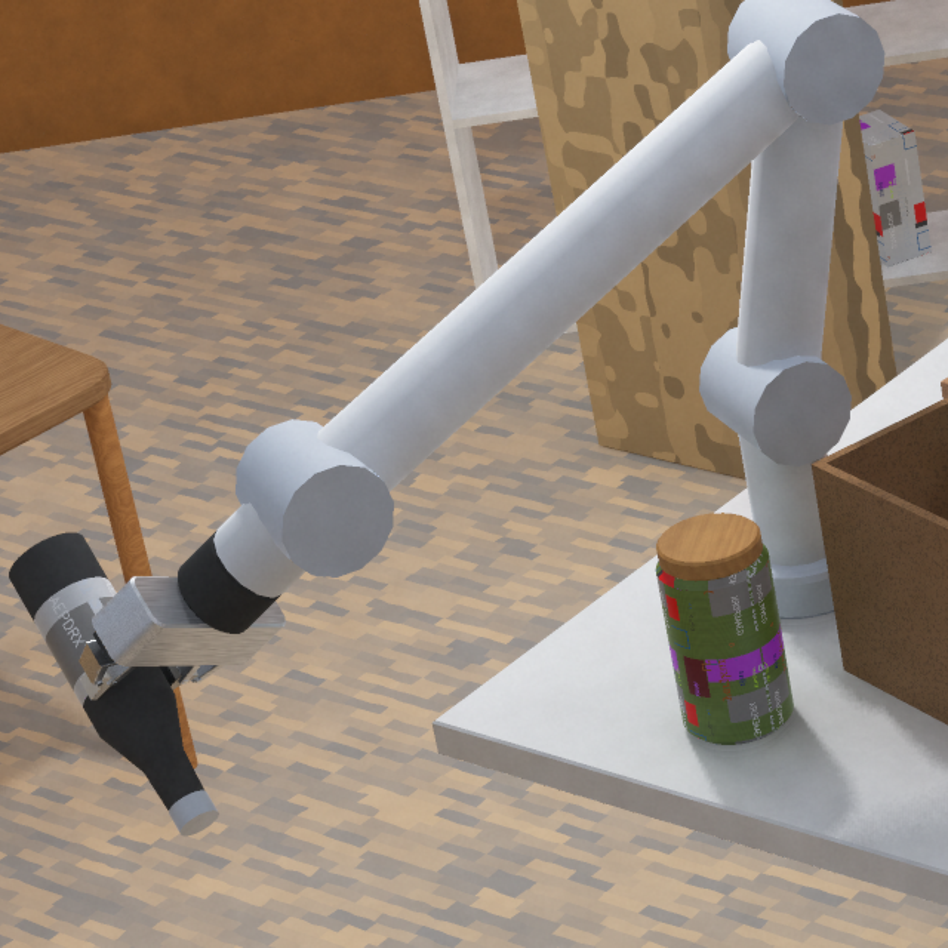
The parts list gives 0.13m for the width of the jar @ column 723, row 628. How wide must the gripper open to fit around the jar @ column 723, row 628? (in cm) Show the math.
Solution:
True size = 13.0 cm (as stated)
There's nothing to calculate: the width is 13.0 cm.
